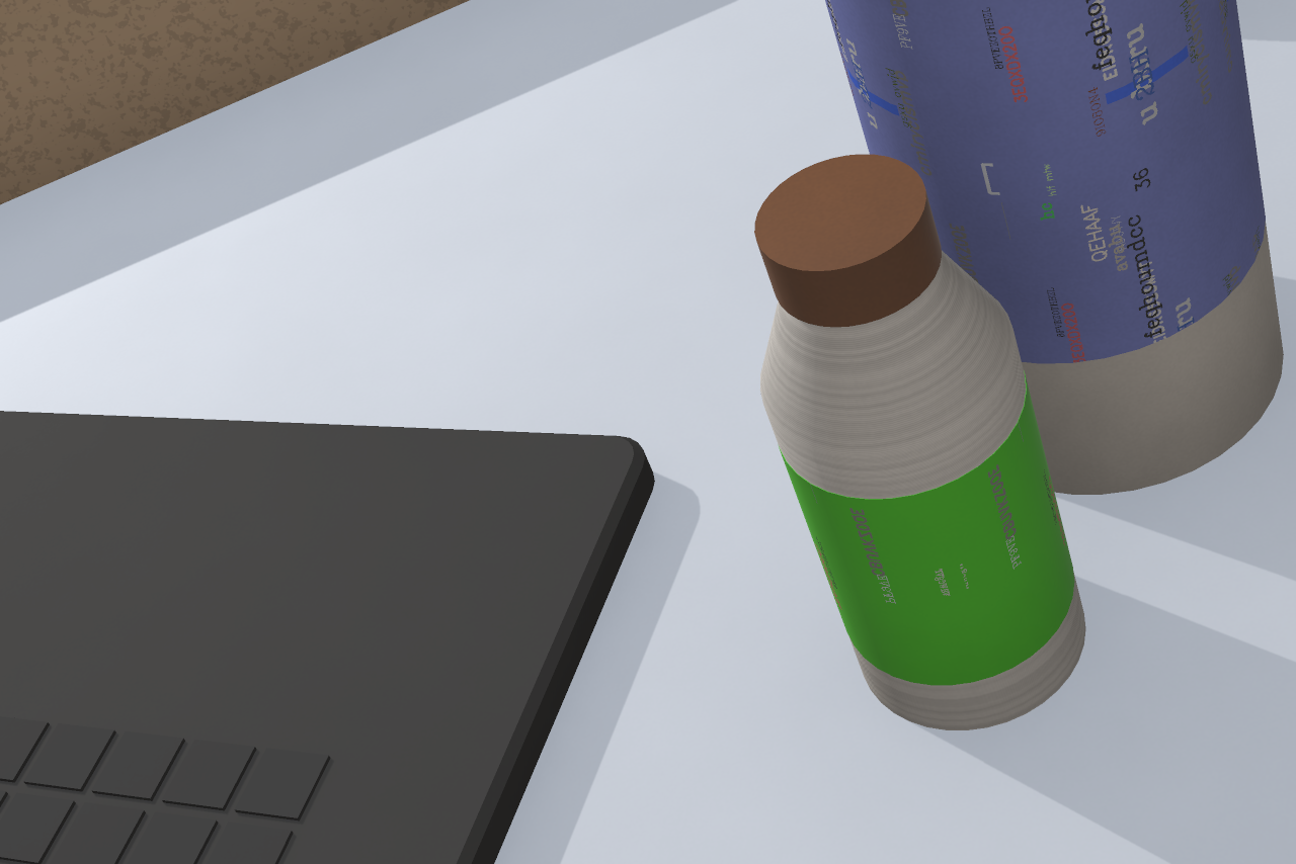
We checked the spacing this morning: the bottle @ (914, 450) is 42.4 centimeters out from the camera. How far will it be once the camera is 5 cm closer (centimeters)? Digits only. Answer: 37.4
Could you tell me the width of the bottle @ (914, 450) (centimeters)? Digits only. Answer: 5.1
